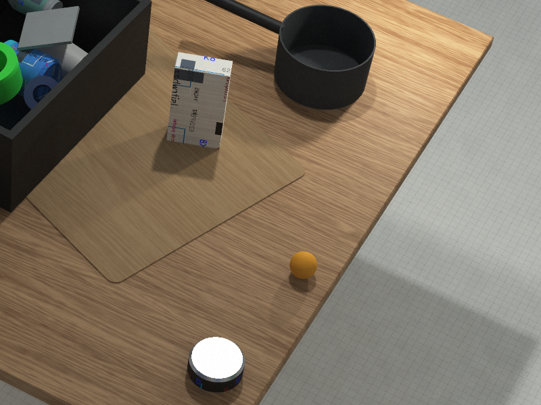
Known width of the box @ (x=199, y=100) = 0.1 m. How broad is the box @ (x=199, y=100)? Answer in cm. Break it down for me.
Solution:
Physical size ≈ 10.0 cm (from the question)
There's nothing to calculate: the width is 10.0 cm.
